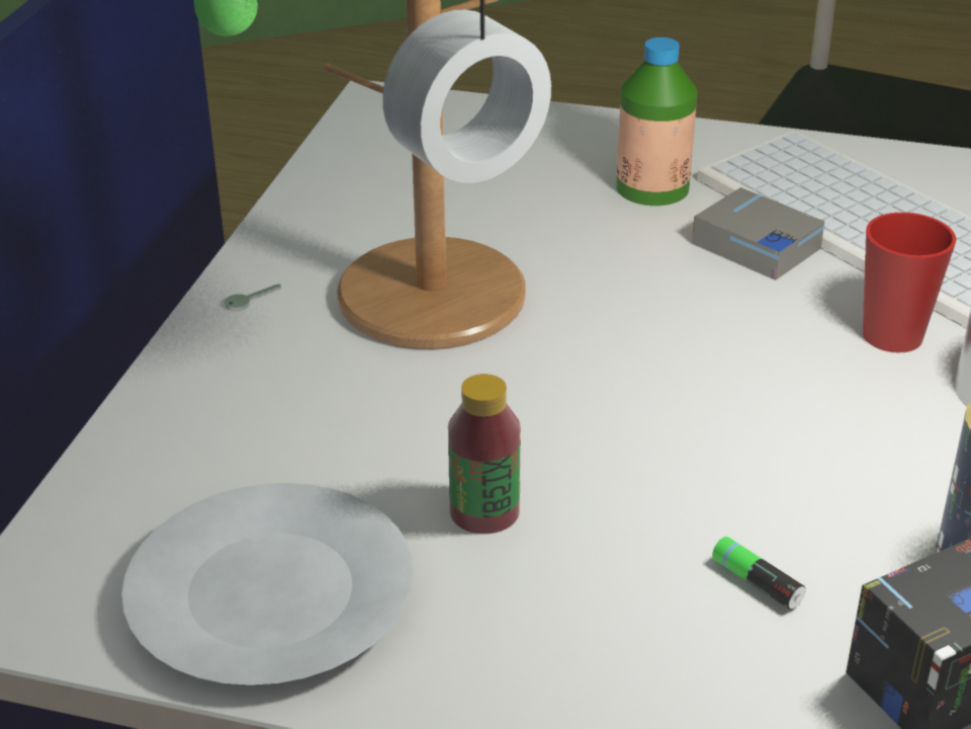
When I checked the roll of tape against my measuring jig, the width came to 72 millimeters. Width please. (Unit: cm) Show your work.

Actual size = 7.2 cm (your figure)
So the width is 7.2 cm.
